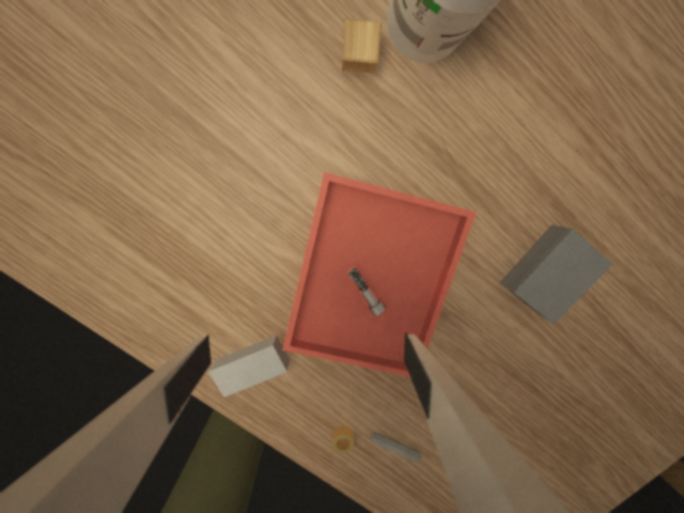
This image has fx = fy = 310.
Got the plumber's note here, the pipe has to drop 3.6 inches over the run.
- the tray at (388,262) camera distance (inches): 9.8
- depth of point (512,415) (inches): 11.4
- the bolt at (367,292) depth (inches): 9.6
